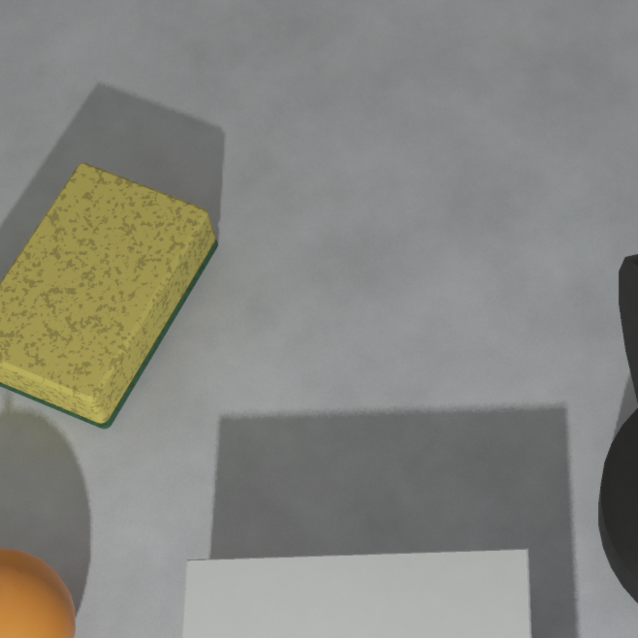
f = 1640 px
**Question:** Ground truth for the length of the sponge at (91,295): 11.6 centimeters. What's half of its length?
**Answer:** 5.8 centimeters.

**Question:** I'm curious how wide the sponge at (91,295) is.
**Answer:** Approximately 7.9 centimeters.

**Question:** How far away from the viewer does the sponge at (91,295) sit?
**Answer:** Approximately 77.9 centimeters.

